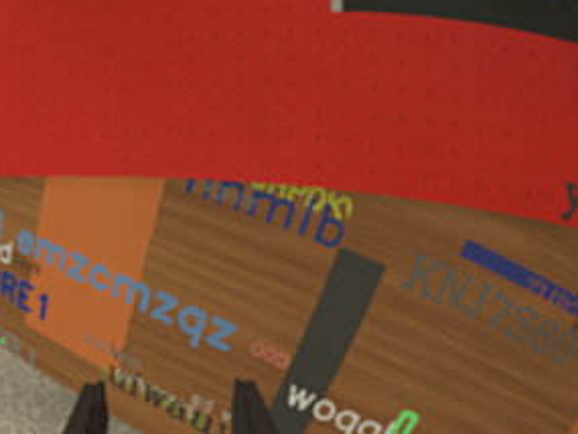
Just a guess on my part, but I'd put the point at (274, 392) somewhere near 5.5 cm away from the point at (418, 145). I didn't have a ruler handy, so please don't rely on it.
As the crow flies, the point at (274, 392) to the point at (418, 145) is 9.2 cm.
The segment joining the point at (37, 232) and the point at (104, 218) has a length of 3.4 cm.
